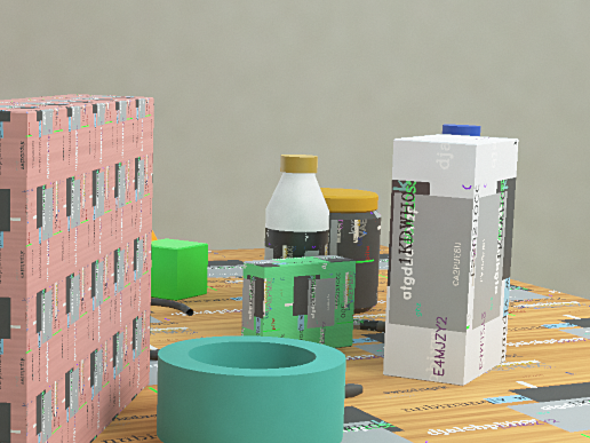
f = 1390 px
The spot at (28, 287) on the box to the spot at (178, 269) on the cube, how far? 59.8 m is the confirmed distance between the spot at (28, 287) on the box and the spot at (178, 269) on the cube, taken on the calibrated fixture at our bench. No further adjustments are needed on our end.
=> That 59.8 m doesn't fit this picture. I'd estimate 59.8 cm.
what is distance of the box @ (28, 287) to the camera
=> 66 cm, roughly.
